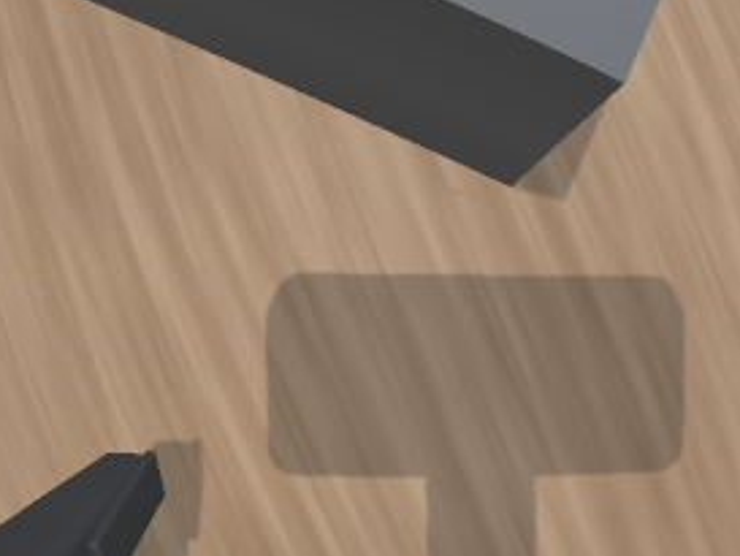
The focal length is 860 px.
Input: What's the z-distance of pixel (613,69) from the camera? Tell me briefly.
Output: Roughly 73 mm from the viewpoint.
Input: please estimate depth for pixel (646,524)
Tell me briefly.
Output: It's 144 mm away.
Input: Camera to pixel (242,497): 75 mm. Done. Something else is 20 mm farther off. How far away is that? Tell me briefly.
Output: Going by the figure you gave, it's 95 mm.
